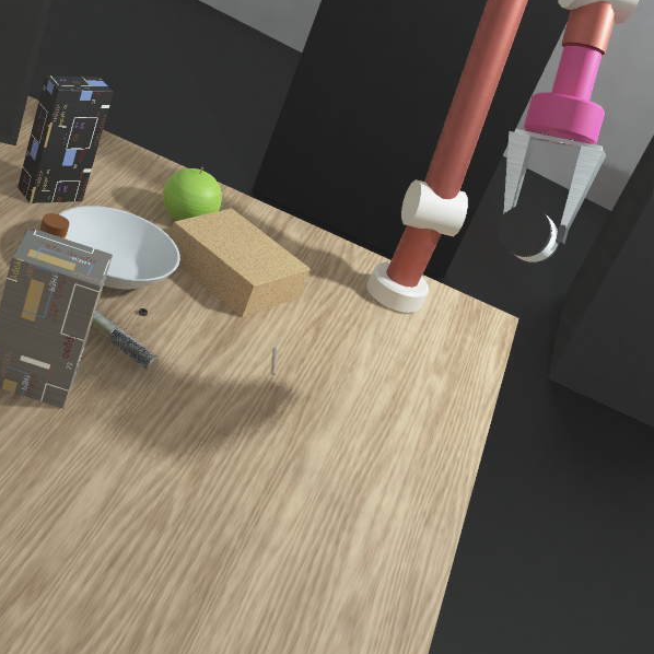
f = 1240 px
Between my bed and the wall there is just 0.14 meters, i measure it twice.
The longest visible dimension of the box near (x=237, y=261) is 0.18 meters.
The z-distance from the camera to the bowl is 1.63 meters.
